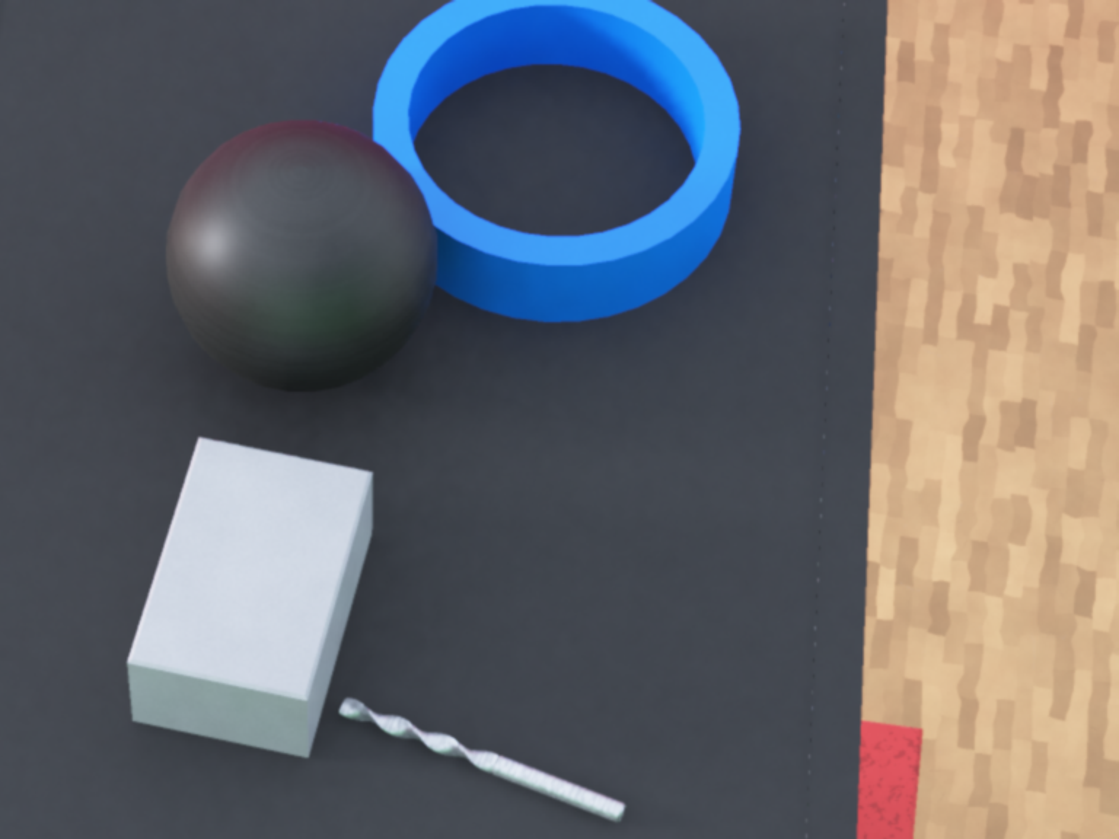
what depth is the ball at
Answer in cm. 88.3 centimeters
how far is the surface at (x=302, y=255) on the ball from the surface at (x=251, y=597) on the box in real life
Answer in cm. 8.3 centimeters
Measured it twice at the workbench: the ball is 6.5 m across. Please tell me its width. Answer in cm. About 6.5 centimeters, going by the photo. Is 6.5 m a typo?
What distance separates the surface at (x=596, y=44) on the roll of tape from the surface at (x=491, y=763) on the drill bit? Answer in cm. 21.5 centimeters
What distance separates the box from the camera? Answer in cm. 86.8 centimeters
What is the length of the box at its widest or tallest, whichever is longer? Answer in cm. 7 centimeters
